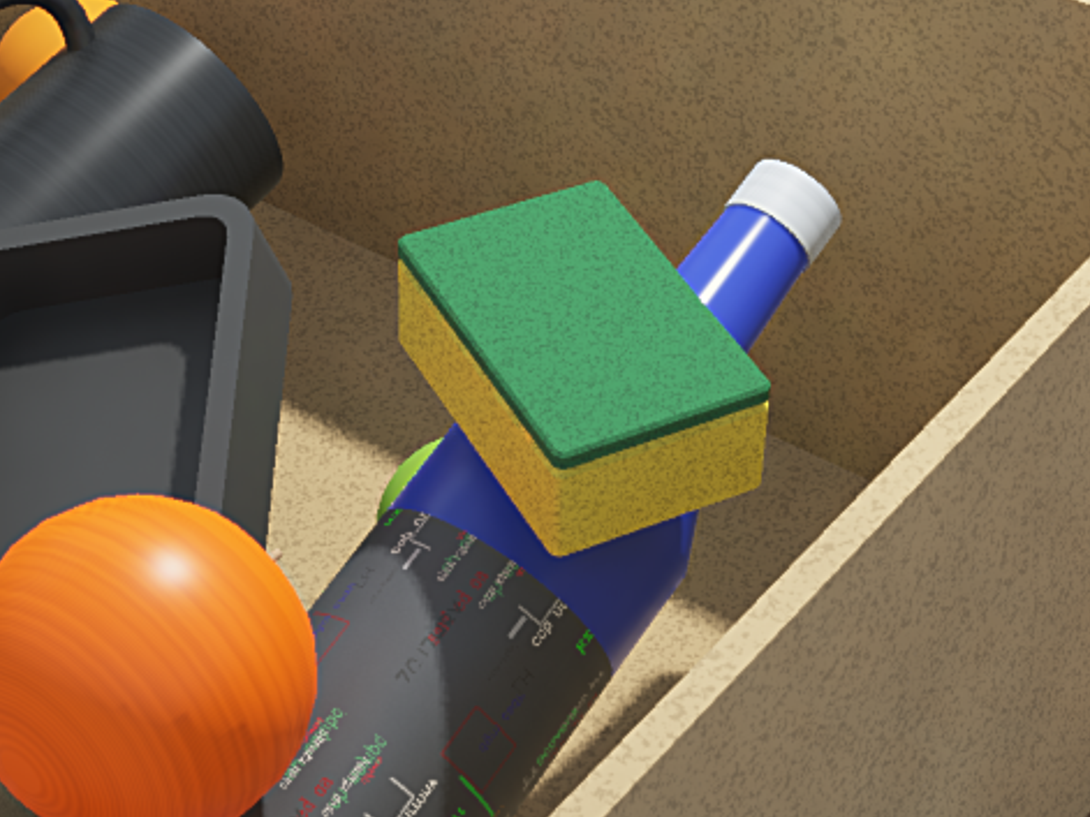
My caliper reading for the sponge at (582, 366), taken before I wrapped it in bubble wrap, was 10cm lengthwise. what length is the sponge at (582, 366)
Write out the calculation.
True span ≈ 10.0 cm (given)
No estimate is needed, so the answer is 10.0 cm.
